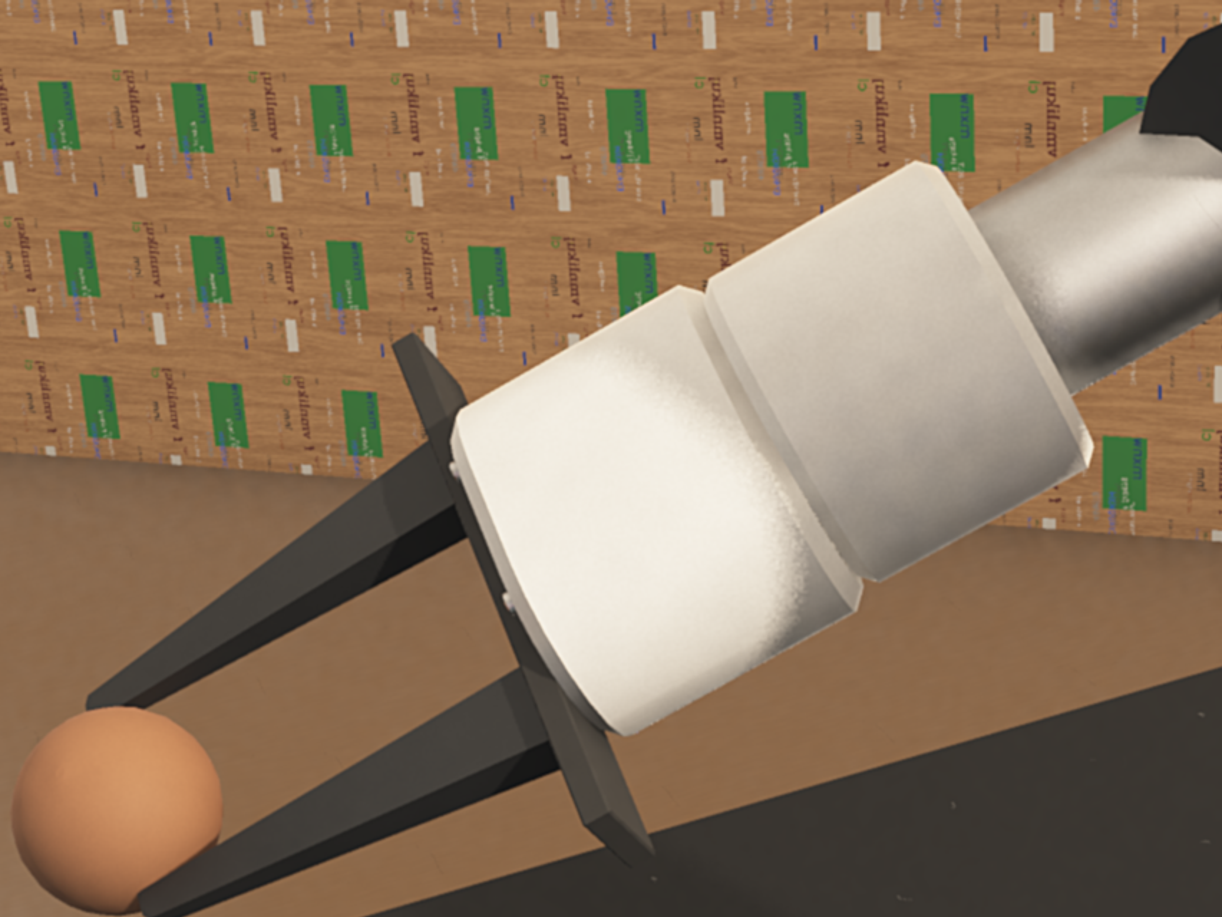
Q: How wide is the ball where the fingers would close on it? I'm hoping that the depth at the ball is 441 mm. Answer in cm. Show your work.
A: Distance: about 51.9 cm
Endpoints: (34, 876), (192, 736)
Size in pixels = sqrt((192 - 34)^2 + (876 - 736)^2) = 211 px
Focal length: about 2560 px
Real size = distance * size in pixels / focal length = 51.9 * 211 / 2560 = 4.3 cm
